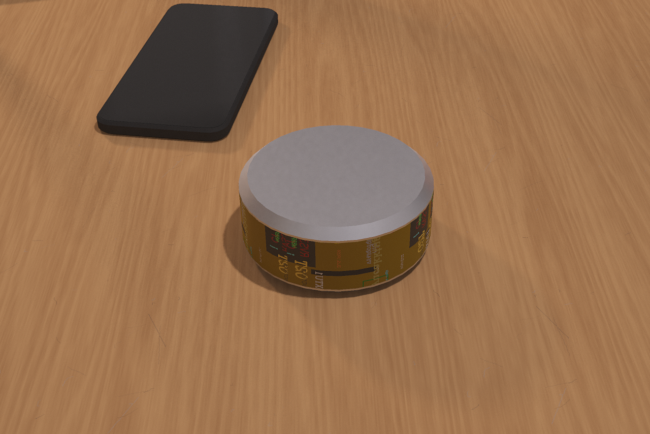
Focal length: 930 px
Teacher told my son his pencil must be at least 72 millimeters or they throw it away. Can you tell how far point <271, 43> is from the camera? 578 millimeters.
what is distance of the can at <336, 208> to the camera 384 millimeters.
